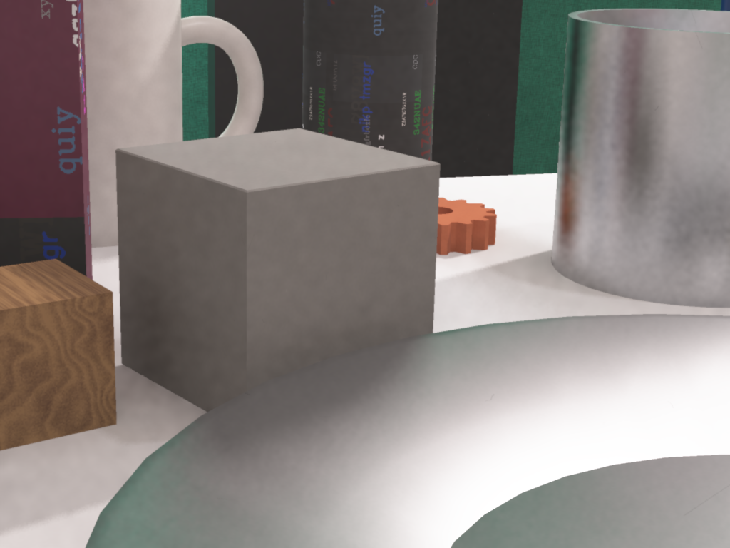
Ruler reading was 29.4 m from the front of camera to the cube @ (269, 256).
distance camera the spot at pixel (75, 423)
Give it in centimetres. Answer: 29.9 cm
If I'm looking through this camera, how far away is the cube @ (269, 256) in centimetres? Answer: It looks closer to 29.4 cm, so I'd double-check that 29.4 m.
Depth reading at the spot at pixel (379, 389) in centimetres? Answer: 29 cm
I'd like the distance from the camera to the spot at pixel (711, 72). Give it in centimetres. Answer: 38.7 cm
